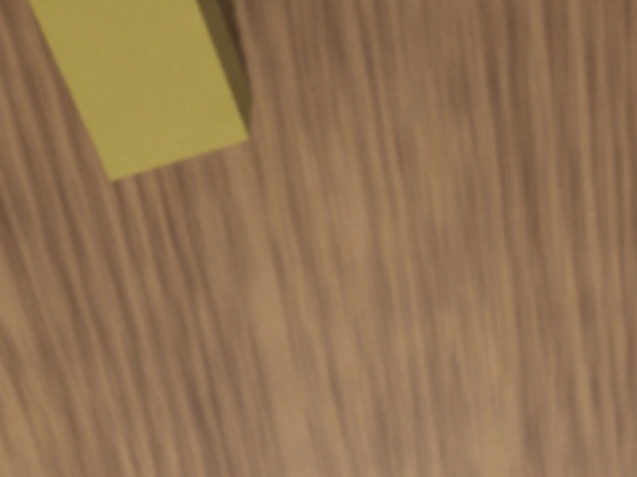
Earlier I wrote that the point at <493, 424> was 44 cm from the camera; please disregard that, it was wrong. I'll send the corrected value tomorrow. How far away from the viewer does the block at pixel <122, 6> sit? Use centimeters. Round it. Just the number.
36

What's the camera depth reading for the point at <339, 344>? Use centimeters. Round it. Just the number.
45

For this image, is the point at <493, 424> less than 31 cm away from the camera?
No

